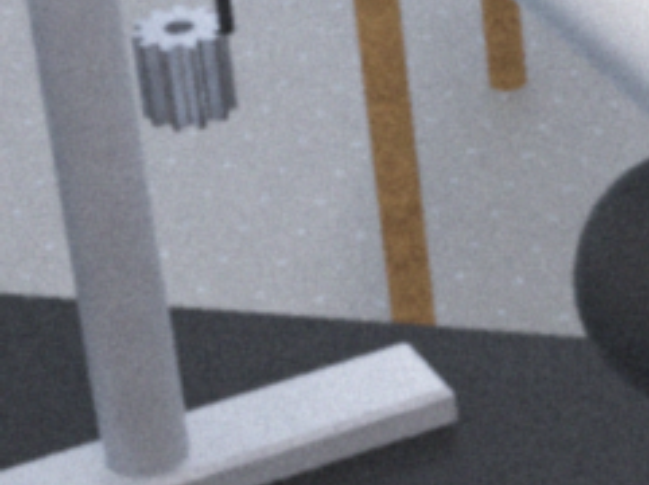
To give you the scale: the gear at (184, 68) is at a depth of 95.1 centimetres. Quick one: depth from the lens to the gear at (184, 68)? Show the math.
Distance: about 95.1 cm (your figure)
Answer: 95.1 cm
